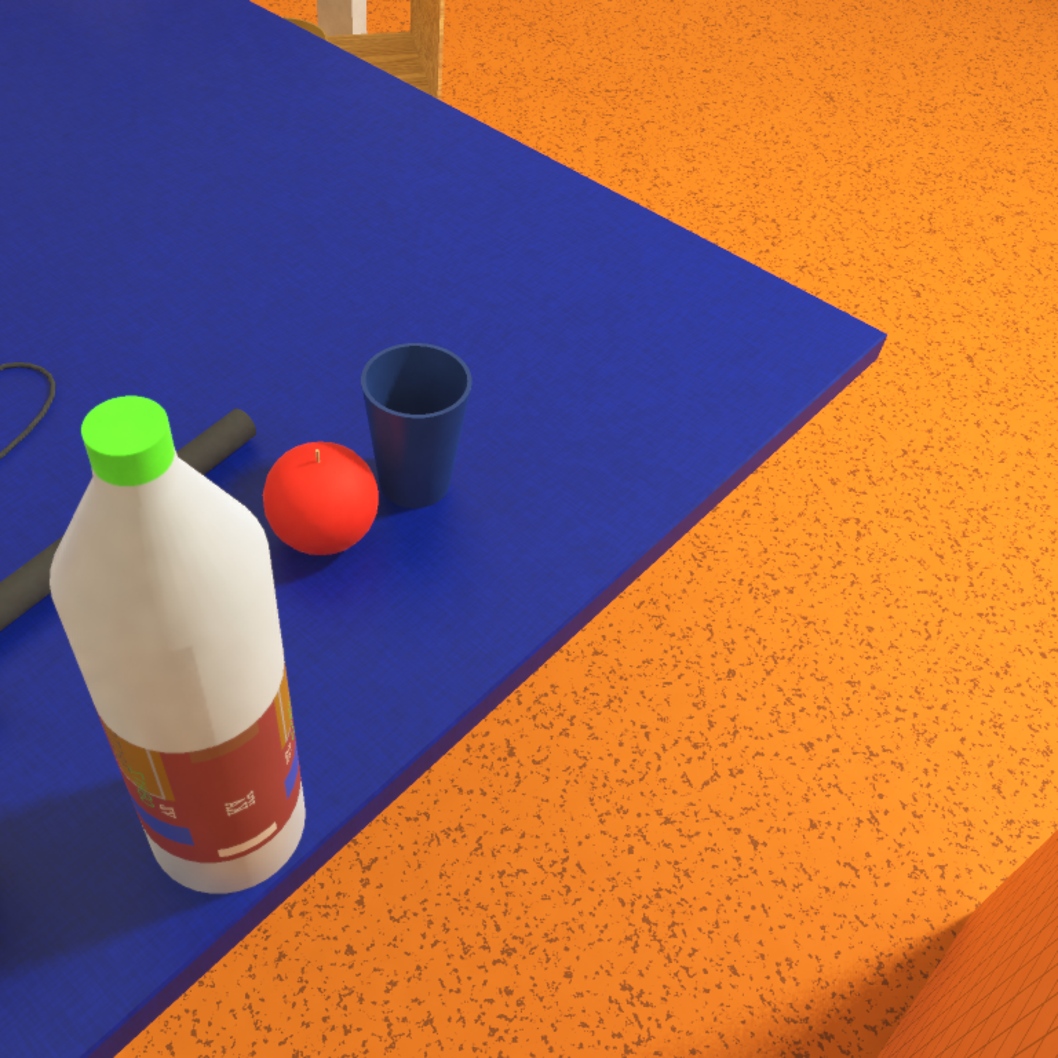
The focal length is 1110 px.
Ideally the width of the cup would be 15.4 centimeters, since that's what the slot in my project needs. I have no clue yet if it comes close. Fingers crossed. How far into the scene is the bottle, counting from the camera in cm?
42.9 cm from the camera.
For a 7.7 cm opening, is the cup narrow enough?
yep
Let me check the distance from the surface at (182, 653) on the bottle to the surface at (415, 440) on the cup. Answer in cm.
The distance is about 32.2 cm.
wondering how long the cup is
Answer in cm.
I make the cup about 11 cm.
